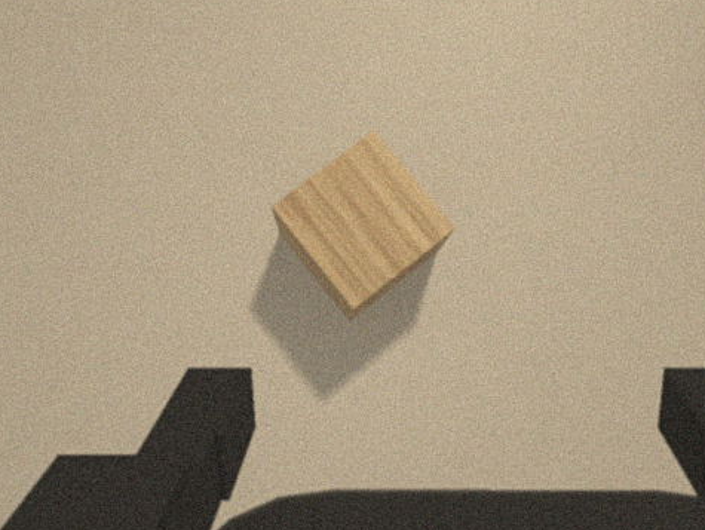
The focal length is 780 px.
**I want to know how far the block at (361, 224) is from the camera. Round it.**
0.2 m.

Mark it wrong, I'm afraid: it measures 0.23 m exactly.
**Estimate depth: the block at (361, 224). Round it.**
0.23 m.

